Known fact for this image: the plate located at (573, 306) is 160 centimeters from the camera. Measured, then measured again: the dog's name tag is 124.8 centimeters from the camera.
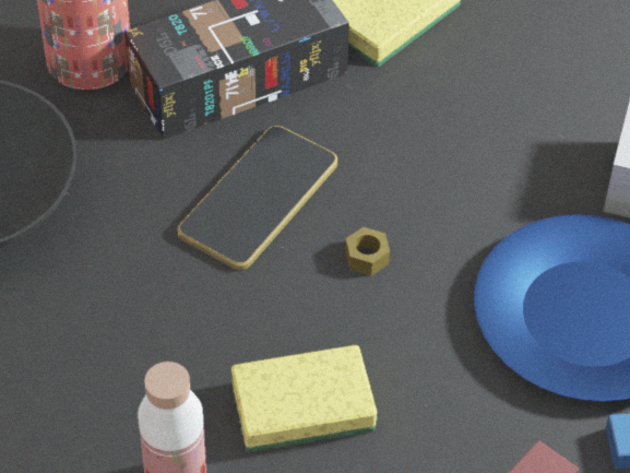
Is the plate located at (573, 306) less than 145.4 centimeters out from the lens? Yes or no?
no
